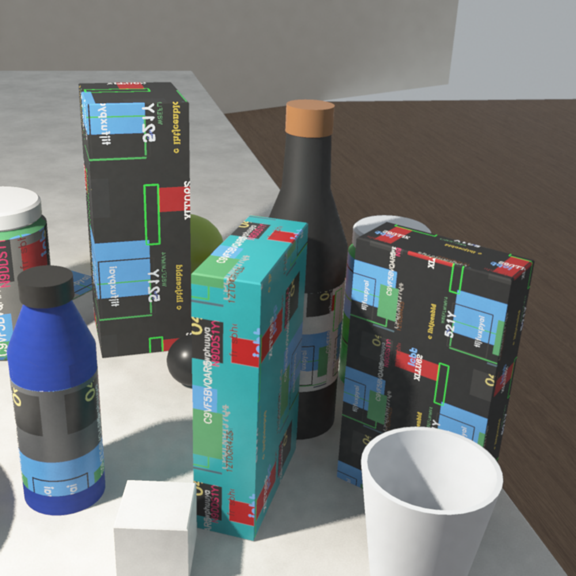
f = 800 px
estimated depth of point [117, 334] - 25.9 inches.
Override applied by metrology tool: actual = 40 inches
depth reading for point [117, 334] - 40 inches.
